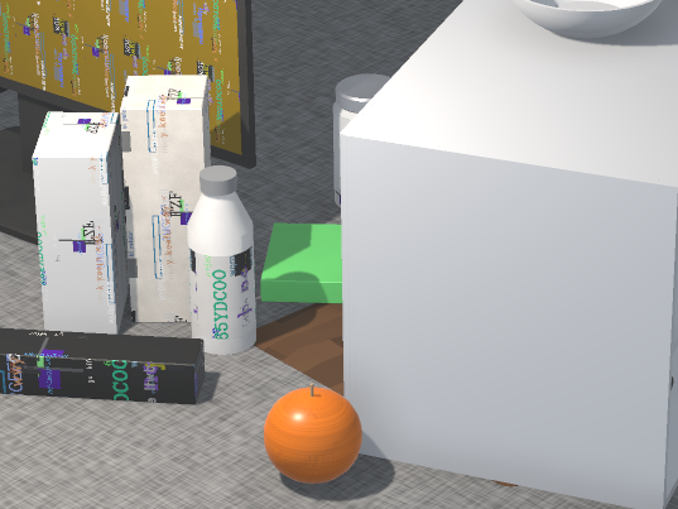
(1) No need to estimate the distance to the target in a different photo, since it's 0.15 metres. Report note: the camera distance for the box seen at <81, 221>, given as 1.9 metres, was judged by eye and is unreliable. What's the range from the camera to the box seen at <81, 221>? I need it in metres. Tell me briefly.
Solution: The box seen at <81, 221> sits 2.26 metres from the camera.
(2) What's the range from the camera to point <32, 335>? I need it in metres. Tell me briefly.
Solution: The range from the camera to point <32, 335> is 2.24 metres.
